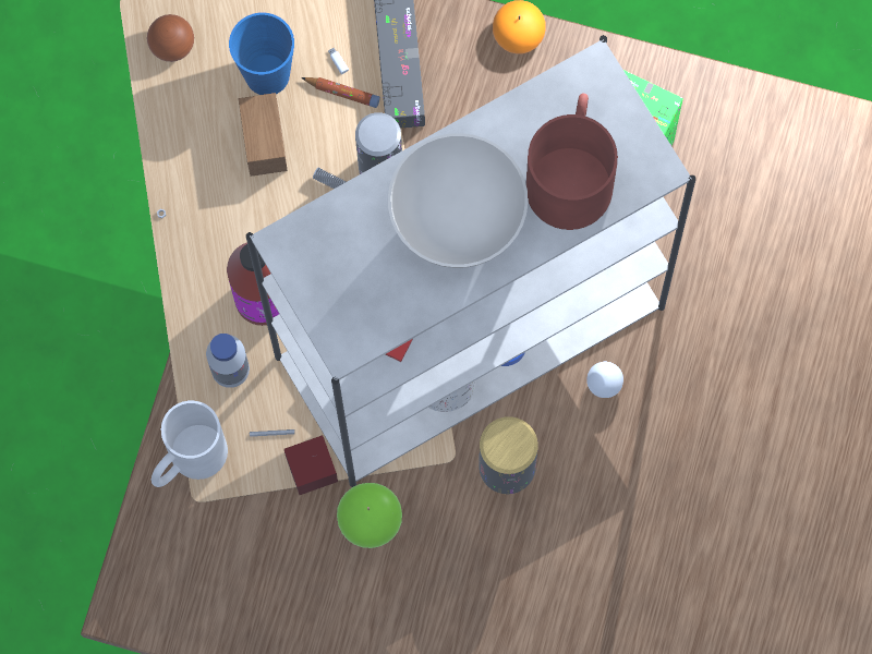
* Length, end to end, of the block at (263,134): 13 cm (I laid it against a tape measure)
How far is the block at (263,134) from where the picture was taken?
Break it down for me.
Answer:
Actual span ≈ 13.0 cm (from the question)
Endpoints: (257, 96), (268, 173)
Apparent span = sqrt((268 - 257)^2 + (173 - 96)^2) = 78 px
Focal length ≈ 3080 px
Depth = focal length * actual span / apparent span = 3080 * 13.0 / 78 = 513.3 cm
